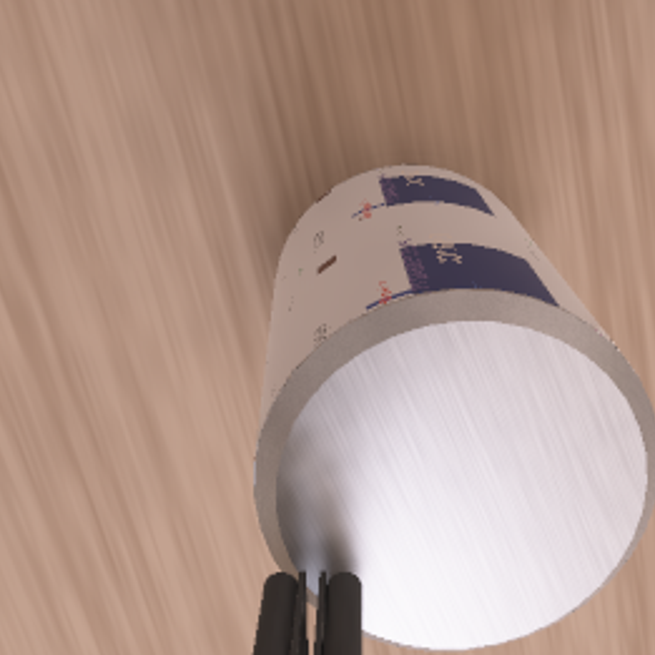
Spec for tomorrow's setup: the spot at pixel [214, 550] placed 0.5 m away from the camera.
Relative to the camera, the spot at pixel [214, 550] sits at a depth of 0.3 m.
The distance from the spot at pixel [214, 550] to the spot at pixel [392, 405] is 0.158 m.
